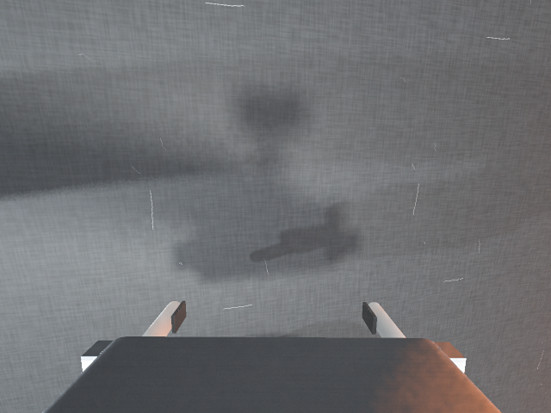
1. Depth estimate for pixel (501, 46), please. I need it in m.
about 0.192m
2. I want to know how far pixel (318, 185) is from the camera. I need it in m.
about 0.187m
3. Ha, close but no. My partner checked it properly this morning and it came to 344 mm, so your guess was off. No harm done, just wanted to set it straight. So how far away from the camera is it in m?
0.344m
